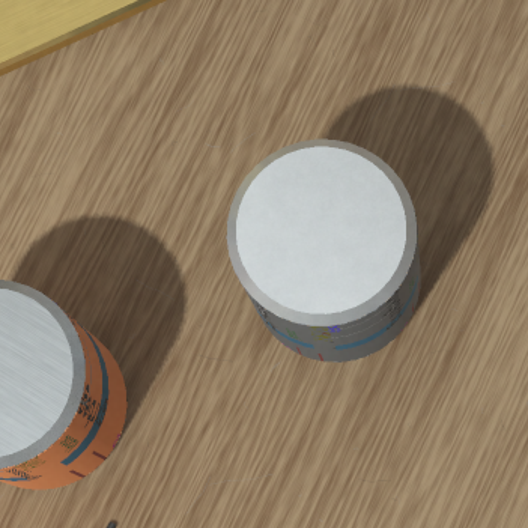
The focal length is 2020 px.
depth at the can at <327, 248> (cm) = 77.9
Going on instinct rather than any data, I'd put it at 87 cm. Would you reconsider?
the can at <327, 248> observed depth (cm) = 77.9
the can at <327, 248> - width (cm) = 7.3
